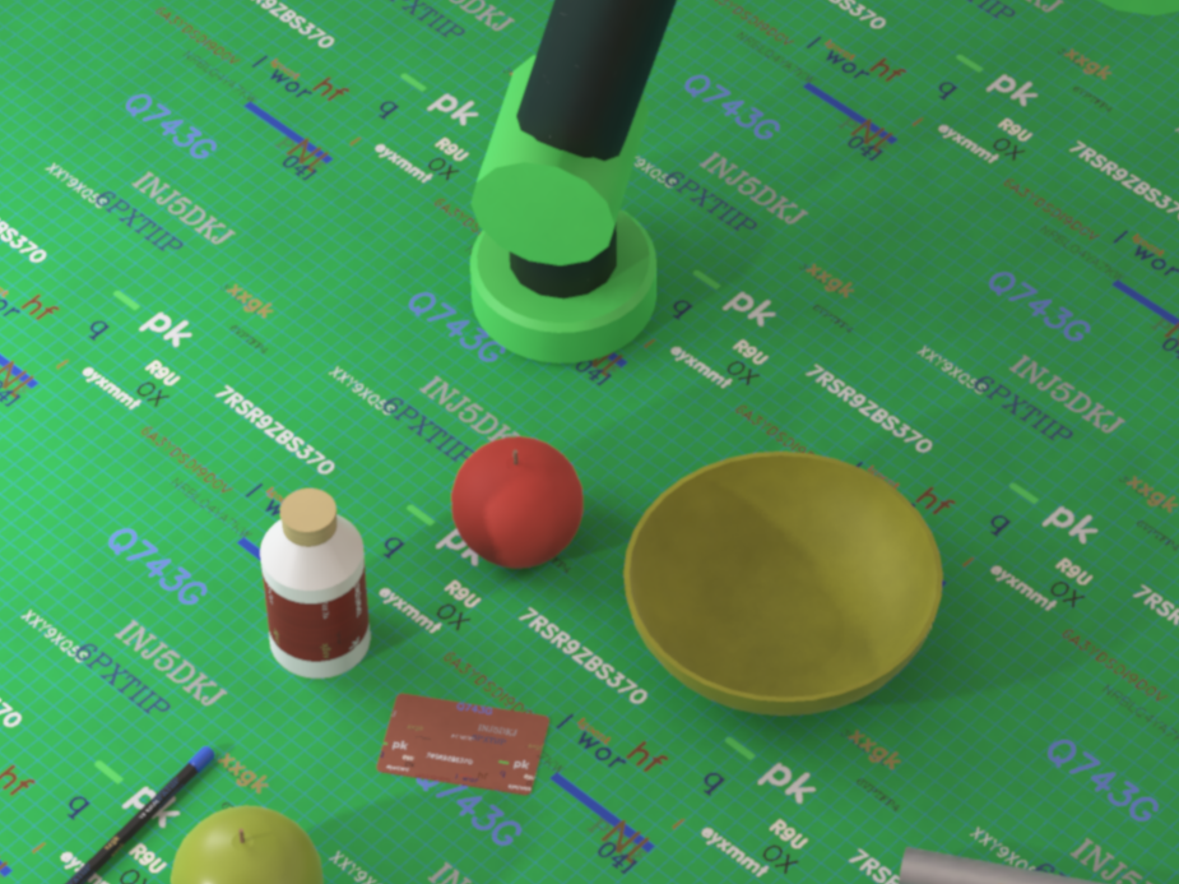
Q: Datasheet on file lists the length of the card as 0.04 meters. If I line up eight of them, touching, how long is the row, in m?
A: 0.32
